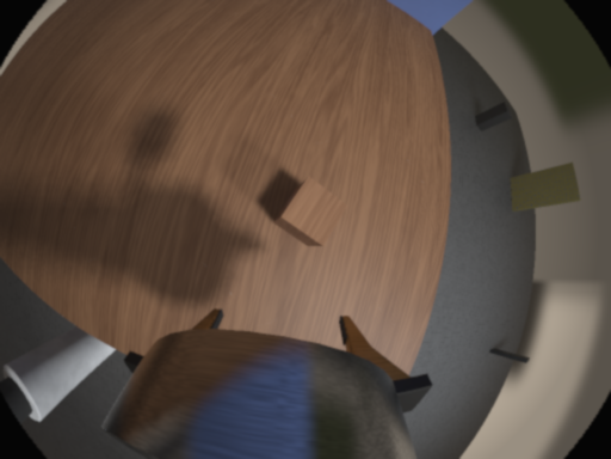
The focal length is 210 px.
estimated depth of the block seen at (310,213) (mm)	137
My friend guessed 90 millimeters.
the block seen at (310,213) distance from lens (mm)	137
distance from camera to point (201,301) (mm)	141
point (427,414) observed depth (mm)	1228
